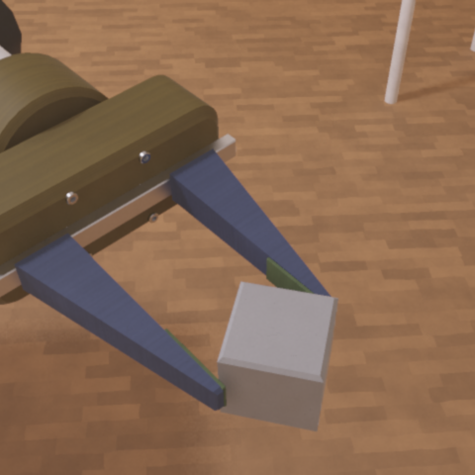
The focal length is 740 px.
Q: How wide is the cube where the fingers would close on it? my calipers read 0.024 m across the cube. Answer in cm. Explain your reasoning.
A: True span = 2.4 cm, as given
No estimate is needed, so the answer is 2.4 cm.
